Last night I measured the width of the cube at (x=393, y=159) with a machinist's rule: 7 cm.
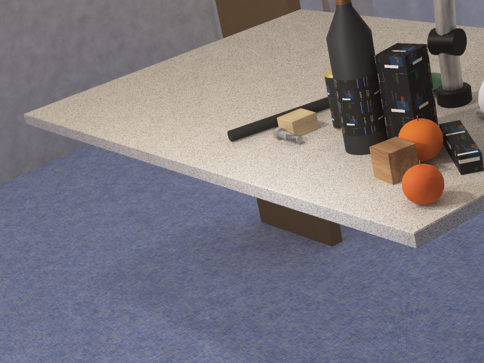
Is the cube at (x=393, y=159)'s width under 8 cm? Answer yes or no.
Yes
